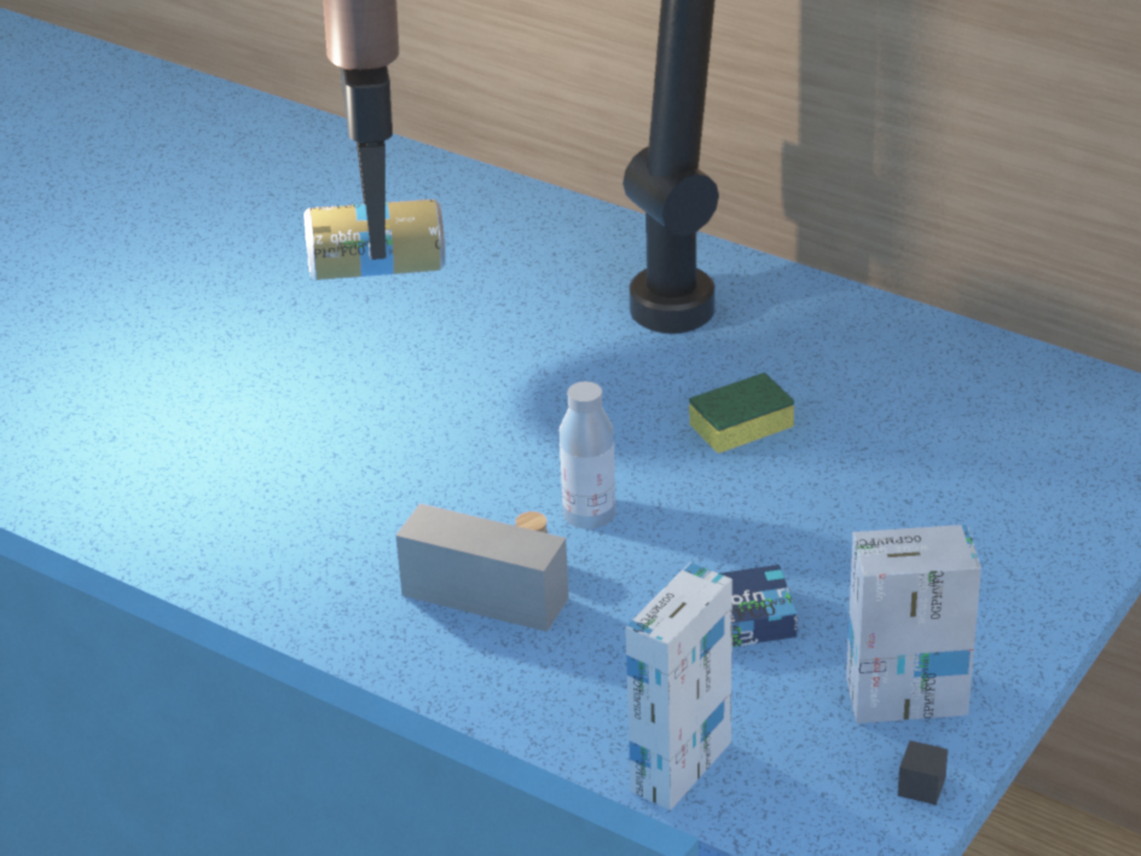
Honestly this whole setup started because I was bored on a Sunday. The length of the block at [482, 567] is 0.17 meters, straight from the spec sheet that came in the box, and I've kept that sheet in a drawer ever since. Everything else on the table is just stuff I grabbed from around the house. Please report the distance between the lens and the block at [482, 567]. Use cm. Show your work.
Real span = 17.0 cm, as given
Endpoints: (396, 546), (567, 587)
Span in the image = √((567 − 396)² + (587 − 546)²) = 176 px
Focal length ≈ 2270 px
Distance from the camera = focal length × real span ÷ span in the image = 2270 × 17.0 ÷ 176 = 219.3 cm
